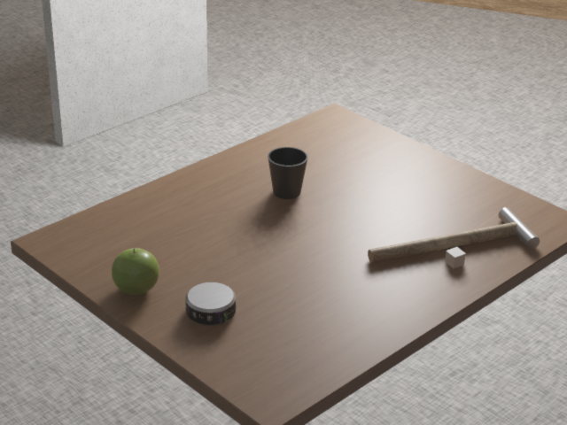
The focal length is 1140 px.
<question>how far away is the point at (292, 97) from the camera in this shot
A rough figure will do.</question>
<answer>~4.2 m</answer>
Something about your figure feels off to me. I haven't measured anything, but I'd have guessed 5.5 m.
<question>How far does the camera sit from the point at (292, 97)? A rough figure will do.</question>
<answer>~4.2 m</answer>
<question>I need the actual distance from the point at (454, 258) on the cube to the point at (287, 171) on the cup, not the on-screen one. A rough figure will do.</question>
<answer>~0.4 m</answer>
